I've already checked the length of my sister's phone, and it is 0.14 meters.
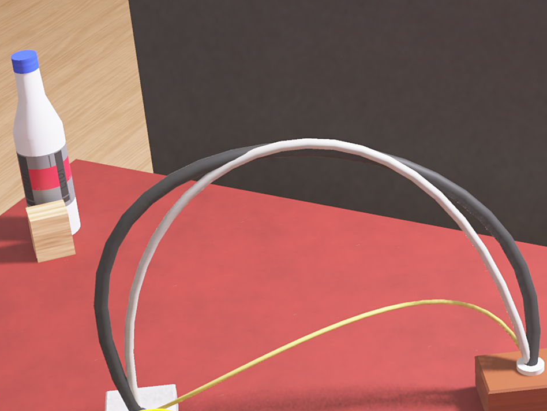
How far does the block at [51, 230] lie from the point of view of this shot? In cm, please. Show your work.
True size ~ 4.6 cm
Endpoints: (31, 234), (70, 227)
Size in pixels = sqrt((70 - 31)**2 + (234 - 227)**2) = 40 px
Focal length ~ 1350 px
Distance = focal length * true size / size in pixels = 1350 * 4.6 / 40 = 155.2 cm
